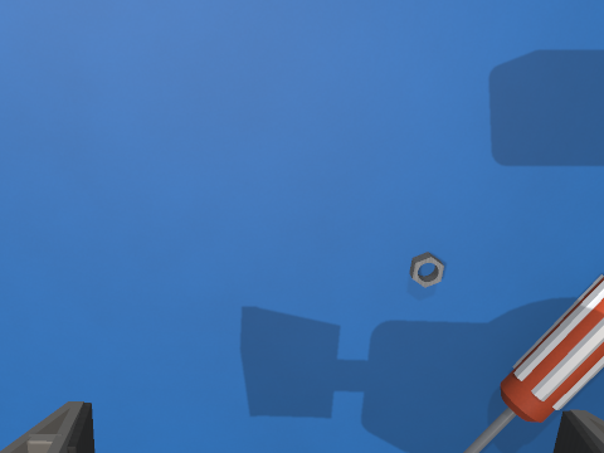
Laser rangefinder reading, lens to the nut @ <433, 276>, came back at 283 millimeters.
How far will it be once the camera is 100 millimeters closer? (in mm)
183 millimeters
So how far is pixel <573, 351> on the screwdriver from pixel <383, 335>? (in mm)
77 millimeters
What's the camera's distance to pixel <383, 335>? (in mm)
295 millimeters
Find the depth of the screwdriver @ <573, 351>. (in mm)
277 millimeters
